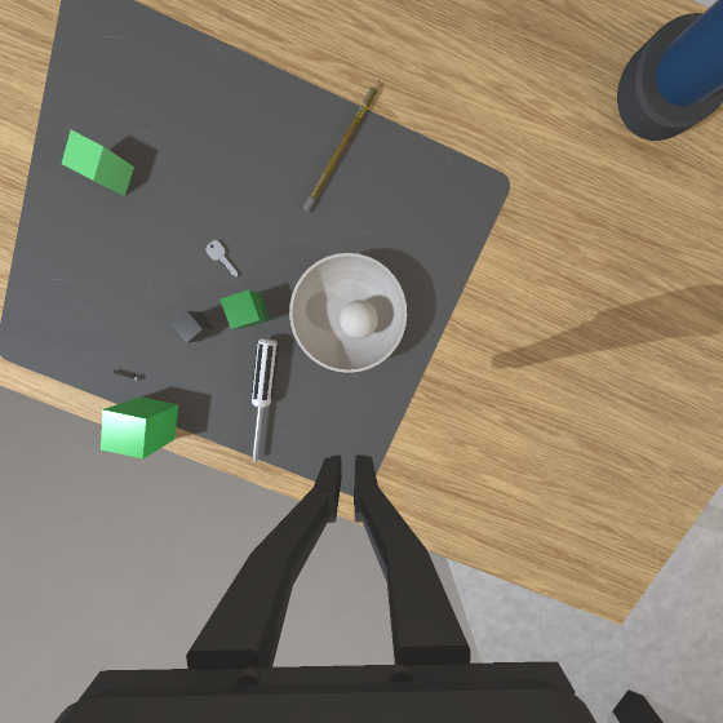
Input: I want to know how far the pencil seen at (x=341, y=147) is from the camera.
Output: 25.6 cm
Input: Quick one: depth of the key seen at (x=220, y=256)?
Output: 27.8 cm
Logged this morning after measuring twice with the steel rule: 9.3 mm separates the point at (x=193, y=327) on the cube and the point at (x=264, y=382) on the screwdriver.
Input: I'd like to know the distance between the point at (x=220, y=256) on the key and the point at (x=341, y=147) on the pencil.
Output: 16.9 cm
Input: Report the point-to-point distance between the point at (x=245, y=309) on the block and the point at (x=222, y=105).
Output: 20.8 cm
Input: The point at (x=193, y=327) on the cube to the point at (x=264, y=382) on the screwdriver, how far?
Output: That 9.3 mm doesn't fit this picture. I'd estimate 9.3 cm.
